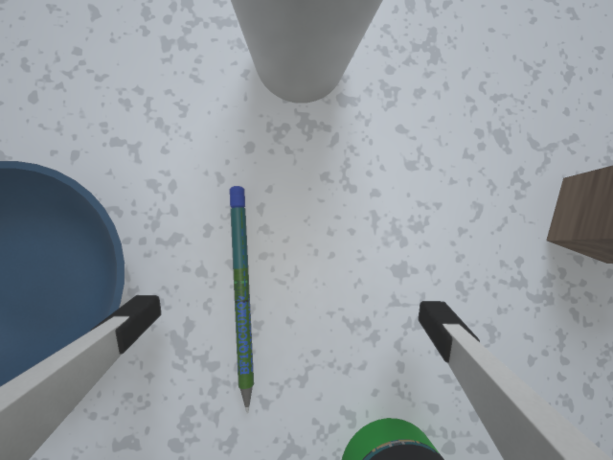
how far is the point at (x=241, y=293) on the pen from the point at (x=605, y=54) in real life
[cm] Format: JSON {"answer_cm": 23.5}
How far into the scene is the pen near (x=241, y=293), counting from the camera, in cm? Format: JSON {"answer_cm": 12.4}
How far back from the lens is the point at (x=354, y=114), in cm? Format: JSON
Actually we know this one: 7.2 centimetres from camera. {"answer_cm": 7.2}
